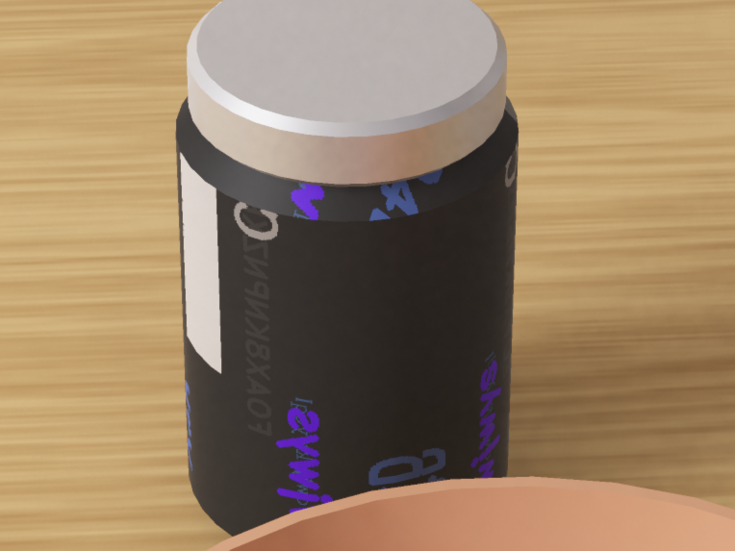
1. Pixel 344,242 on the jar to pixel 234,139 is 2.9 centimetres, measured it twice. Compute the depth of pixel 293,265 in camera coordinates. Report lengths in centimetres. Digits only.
65
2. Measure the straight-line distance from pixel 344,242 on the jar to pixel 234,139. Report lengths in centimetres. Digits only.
2.9
